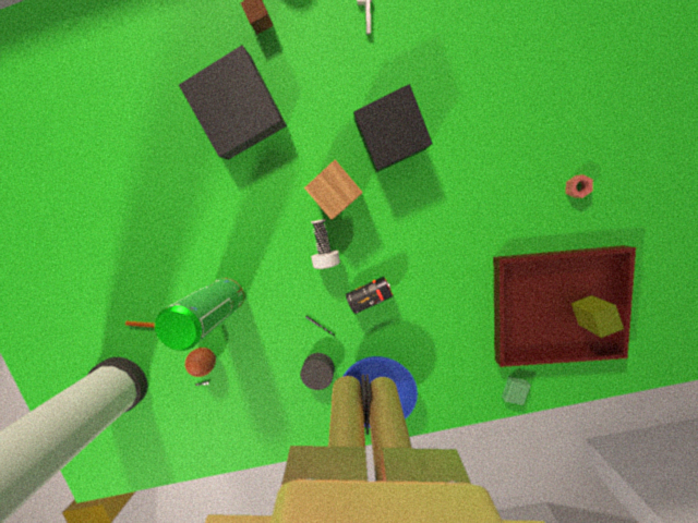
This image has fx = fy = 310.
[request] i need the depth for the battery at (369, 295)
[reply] 42.2 cm
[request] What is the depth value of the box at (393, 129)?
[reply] 36.6 cm
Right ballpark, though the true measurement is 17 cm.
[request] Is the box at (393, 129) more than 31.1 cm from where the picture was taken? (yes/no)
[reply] no
